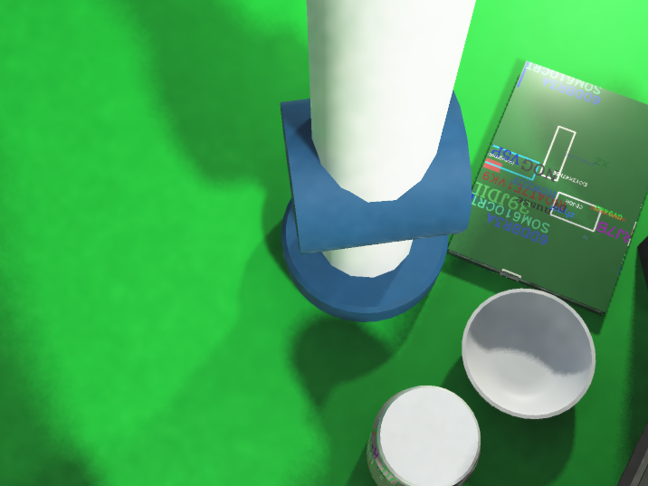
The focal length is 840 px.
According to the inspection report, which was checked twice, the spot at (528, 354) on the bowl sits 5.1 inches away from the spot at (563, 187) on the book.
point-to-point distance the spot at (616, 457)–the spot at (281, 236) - 10.7 inches
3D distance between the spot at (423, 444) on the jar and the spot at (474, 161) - 9.8 inches
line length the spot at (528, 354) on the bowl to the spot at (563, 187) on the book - 5.1 inches
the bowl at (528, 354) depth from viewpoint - 23.2 inches
